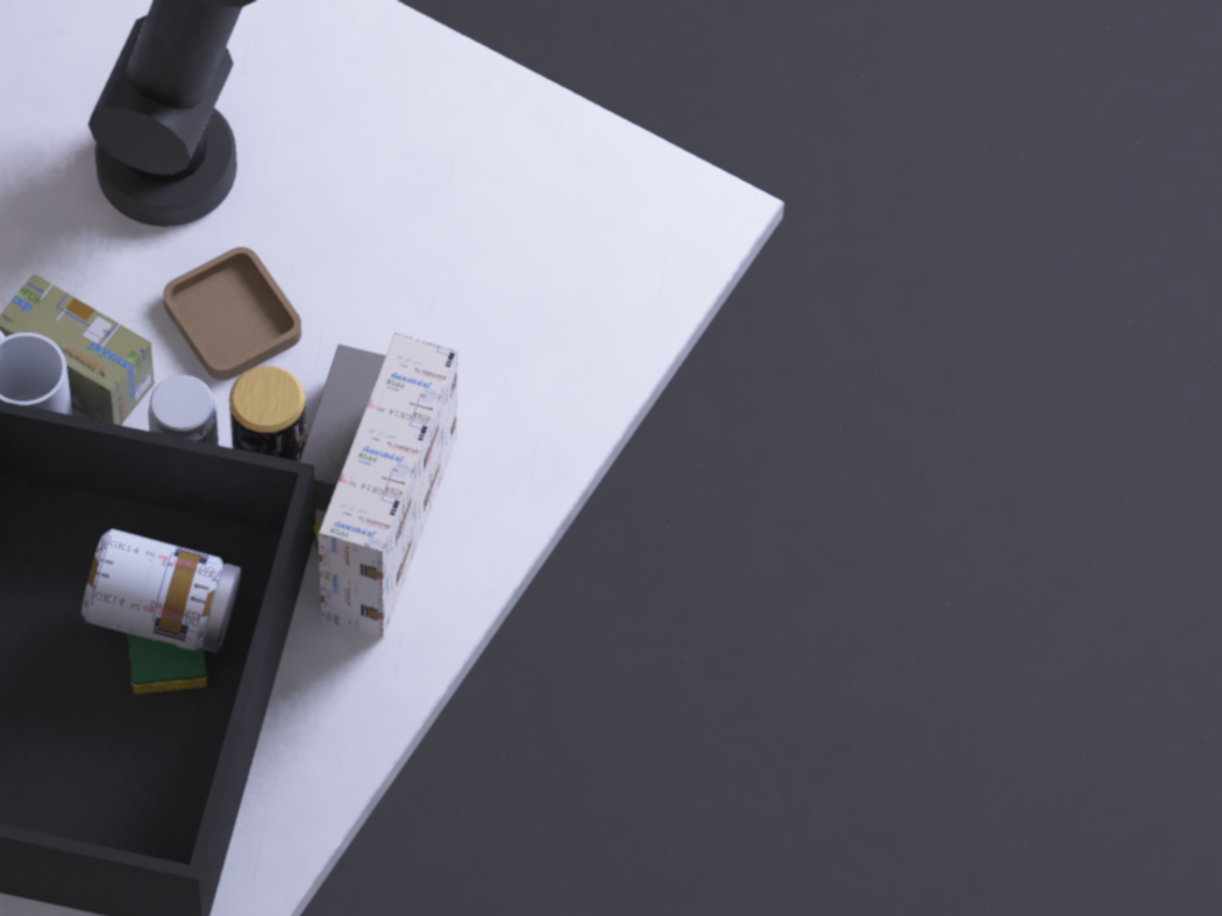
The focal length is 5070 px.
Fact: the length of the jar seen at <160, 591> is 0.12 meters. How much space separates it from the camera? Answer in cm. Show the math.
Actual span = 12.0 cm (given)
Edge pixels: (90, 573), (230, 610)
Span in pixels = √((230 - 90)² + (610 - 573)²) = 145 px
Distance from the camera = focal length · actual span / span in pixels = 5070 · 12.0 / 145 = 419.6 cm
